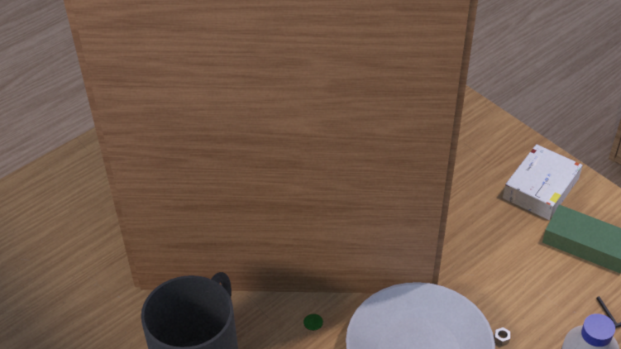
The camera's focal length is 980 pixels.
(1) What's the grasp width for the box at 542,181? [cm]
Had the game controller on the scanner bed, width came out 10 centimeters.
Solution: 6.8 centimeters
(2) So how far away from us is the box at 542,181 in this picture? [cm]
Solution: 118.8 centimeters
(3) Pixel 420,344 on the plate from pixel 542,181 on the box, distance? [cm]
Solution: 27.4 centimeters
